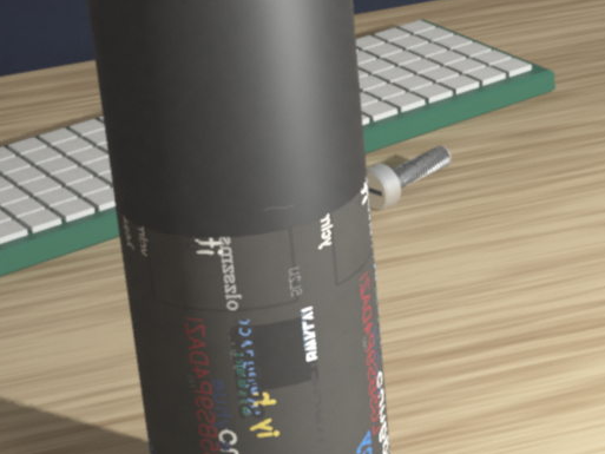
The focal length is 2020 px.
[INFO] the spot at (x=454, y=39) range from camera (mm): 1217
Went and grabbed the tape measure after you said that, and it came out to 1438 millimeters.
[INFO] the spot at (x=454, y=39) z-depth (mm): 1438
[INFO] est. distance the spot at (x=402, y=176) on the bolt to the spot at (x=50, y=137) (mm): 251
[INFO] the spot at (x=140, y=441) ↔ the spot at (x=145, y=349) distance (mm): 186
